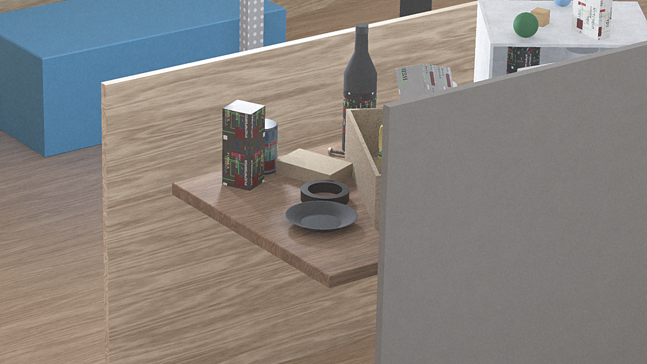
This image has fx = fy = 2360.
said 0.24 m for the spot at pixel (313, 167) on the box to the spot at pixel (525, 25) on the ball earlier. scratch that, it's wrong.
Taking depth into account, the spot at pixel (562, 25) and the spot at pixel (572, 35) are 0.07 m apart.
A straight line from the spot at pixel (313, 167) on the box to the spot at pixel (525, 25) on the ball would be 0.57 m long.
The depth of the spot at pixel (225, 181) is 5.22 m.
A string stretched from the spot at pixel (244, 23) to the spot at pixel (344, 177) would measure 1.41 m.
